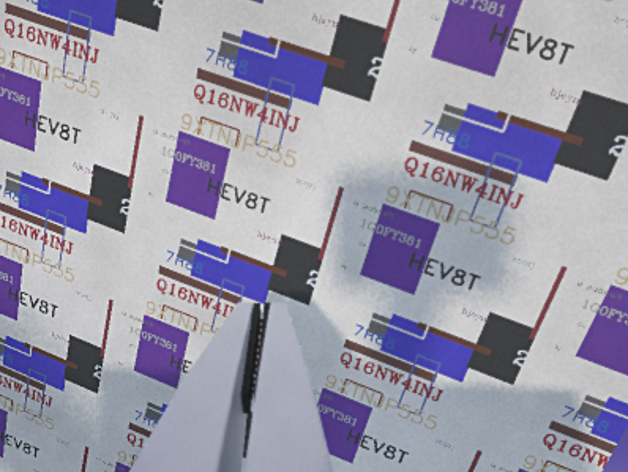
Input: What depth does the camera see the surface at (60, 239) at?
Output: 198 mm
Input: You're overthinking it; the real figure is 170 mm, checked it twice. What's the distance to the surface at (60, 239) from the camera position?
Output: 170 mm
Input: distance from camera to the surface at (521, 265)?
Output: 136 mm
